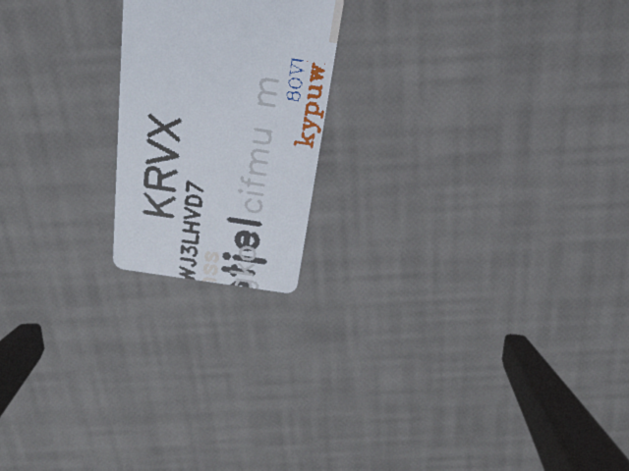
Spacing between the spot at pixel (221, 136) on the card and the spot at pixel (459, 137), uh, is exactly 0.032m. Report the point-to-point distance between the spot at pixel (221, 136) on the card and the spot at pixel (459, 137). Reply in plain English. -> It comes to 0.032m.
